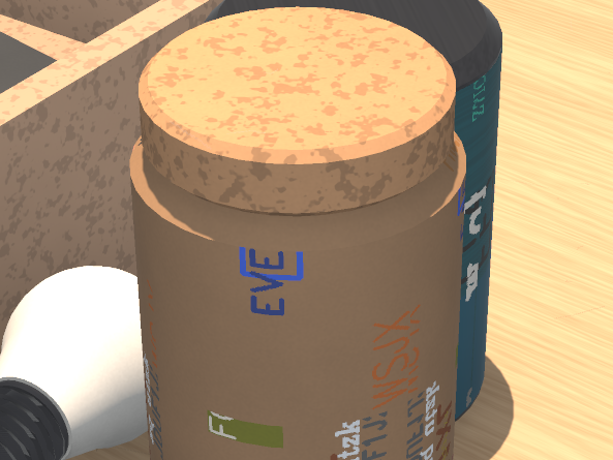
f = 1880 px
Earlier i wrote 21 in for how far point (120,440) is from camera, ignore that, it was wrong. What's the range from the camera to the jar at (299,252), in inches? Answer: 14.3 in
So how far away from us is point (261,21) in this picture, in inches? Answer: 15.8 in
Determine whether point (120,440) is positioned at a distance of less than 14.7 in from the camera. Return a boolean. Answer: False
